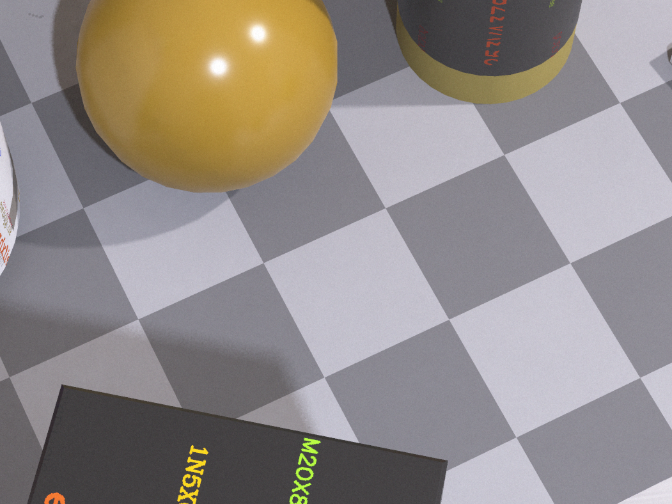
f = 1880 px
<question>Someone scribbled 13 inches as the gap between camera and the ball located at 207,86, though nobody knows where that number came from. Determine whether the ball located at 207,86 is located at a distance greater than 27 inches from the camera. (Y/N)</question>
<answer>N.</answer>
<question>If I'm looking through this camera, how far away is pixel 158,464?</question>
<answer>Approximately 12 inches.</answer>
